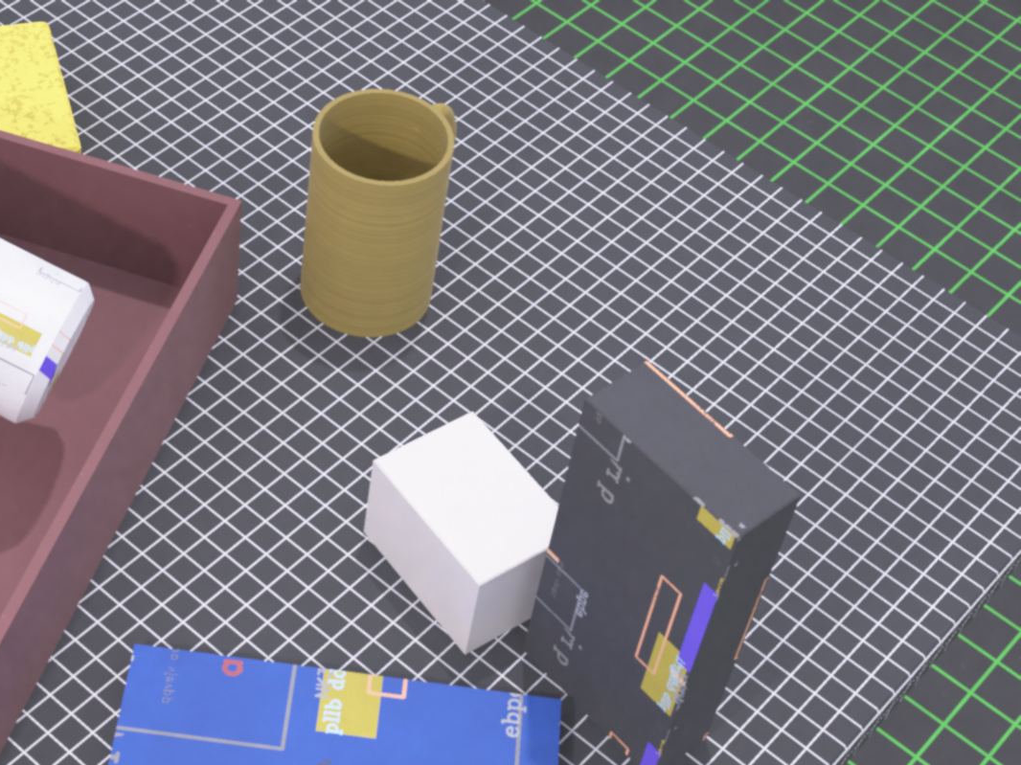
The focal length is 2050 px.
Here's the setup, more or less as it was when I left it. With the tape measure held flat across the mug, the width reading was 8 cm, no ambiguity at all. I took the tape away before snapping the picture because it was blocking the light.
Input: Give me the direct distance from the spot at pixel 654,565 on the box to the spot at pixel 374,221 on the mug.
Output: 31 cm
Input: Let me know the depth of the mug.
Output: 119 cm
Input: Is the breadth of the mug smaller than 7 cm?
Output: no
